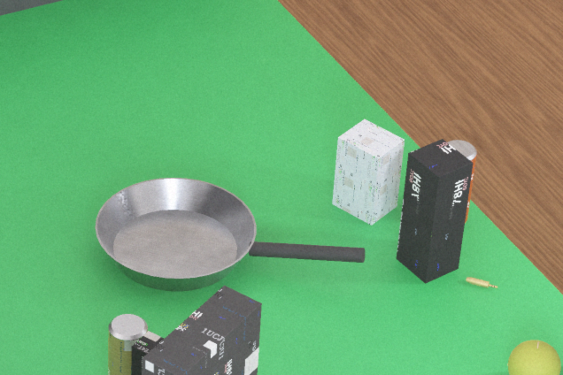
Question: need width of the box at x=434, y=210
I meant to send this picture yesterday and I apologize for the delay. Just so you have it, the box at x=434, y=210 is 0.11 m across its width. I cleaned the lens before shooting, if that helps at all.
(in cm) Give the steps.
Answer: Actual size = 11.0 cm (from the question)
No estimate is needed, so the answer is 11.0 cm.
